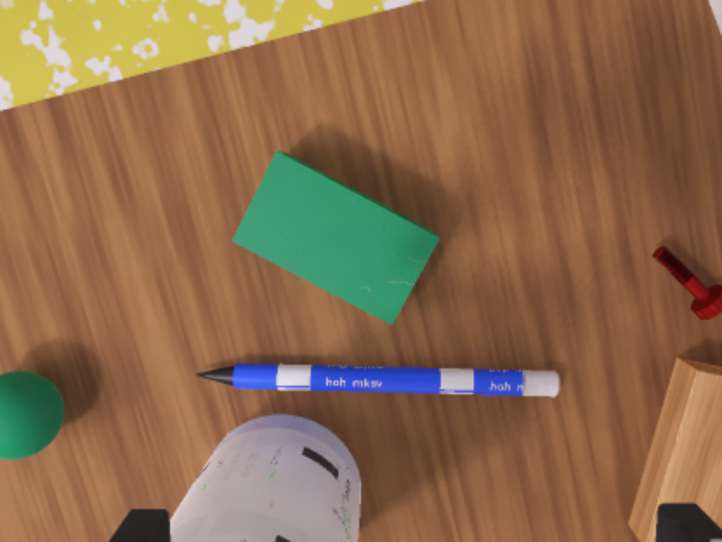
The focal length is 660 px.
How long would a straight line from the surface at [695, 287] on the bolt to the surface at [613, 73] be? 8.7 centimeters
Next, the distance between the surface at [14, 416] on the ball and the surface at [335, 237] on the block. 13.7 centimeters
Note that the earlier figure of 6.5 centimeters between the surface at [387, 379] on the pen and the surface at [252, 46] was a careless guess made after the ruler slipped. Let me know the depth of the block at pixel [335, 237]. 23.7 centimeters
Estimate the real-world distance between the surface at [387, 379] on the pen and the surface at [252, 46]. 13.9 centimeters
